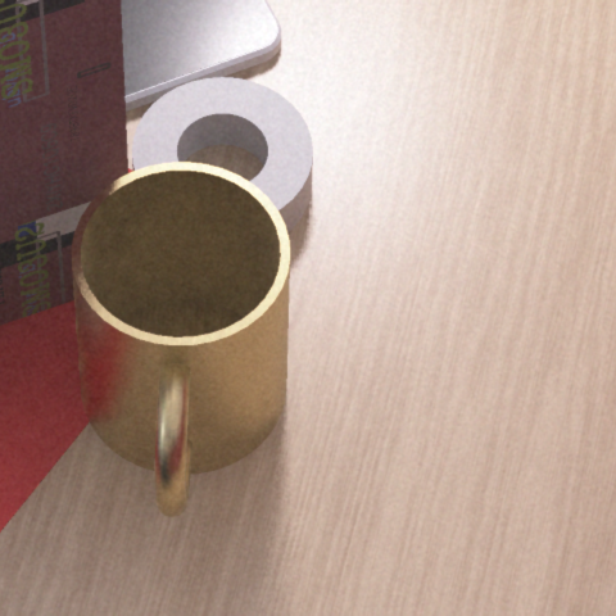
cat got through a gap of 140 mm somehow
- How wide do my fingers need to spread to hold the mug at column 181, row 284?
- 69 mm
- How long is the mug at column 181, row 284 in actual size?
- 114 mm
